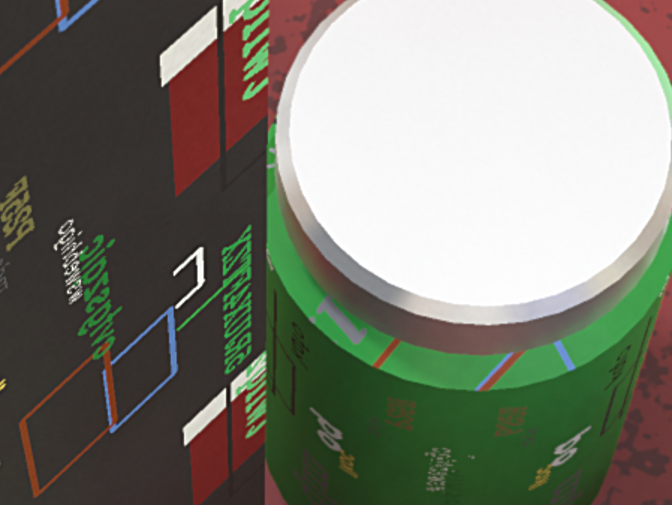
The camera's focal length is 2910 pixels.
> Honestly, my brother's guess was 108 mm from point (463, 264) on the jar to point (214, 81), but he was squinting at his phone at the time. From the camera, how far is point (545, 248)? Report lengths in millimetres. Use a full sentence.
Measured from the camera, point (545, 248) is 406 mm away.
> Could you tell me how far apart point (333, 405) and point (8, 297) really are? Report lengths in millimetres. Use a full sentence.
The direct distance between point (333, 405) and point (8, 297) works out to 186 mm.
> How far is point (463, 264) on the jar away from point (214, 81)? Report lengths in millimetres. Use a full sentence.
The segment joining point (463, 264) on the jar and point (214, 81) has a length of 146 mm.
